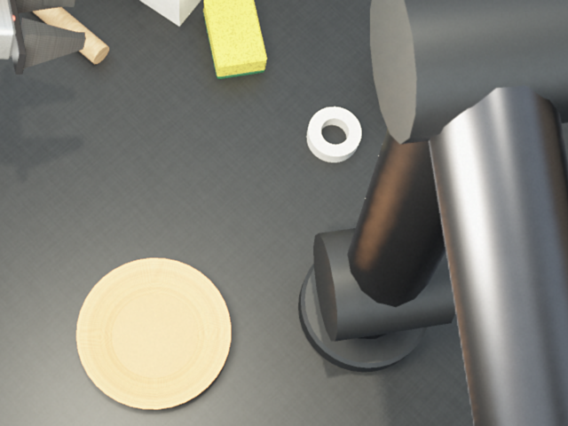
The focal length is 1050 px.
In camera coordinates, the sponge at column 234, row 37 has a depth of 117 cm.
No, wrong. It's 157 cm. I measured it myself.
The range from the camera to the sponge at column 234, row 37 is 157 cm.
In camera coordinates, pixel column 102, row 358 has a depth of 143 cm.
